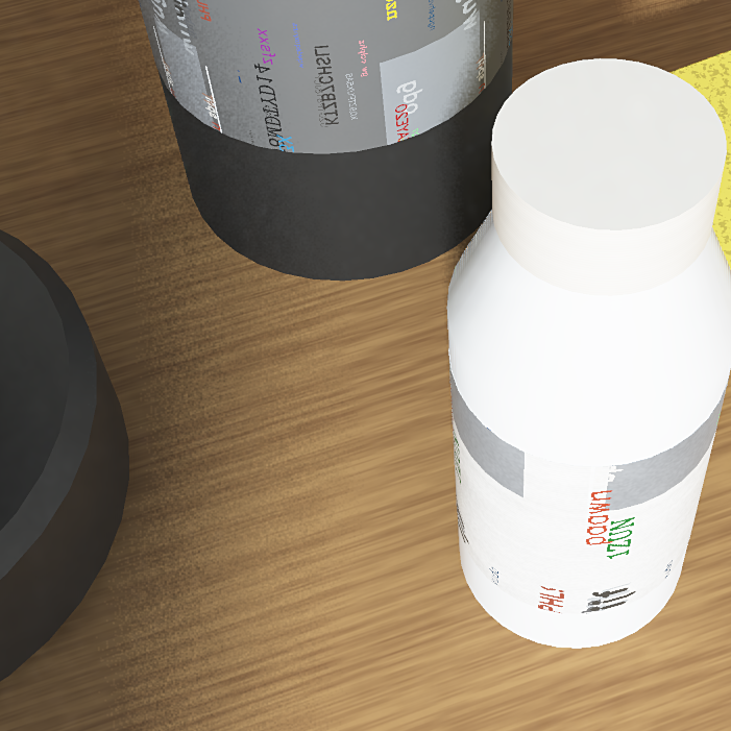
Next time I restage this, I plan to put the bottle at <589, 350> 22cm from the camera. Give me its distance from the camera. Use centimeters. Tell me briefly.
The depth at the bottle at <589, 350> is 18.8cm.
